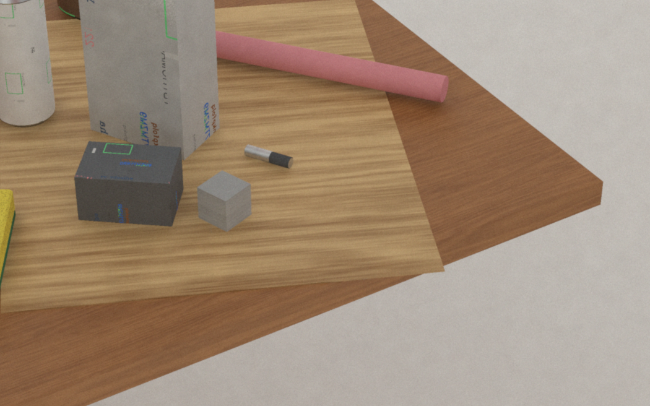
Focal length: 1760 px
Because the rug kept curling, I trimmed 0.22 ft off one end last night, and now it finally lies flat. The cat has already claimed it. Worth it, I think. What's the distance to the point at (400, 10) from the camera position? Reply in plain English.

The depth is 11.7 ft.

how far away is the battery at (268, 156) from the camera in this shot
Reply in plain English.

Roughly 5 ft.

